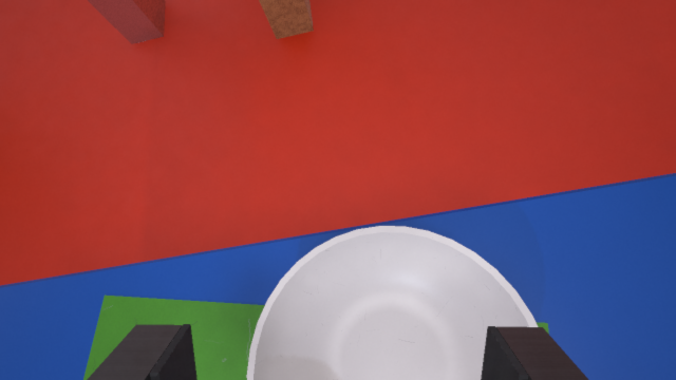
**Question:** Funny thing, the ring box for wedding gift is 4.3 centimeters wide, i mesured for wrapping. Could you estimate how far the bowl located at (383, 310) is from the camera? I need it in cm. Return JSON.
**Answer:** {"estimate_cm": 17.6}

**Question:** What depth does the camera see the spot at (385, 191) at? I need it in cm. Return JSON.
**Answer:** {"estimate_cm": 102.2}

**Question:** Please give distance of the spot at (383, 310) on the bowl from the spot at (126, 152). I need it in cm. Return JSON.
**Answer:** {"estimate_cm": 129.7}

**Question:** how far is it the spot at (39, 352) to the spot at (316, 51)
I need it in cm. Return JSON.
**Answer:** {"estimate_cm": 117.1}

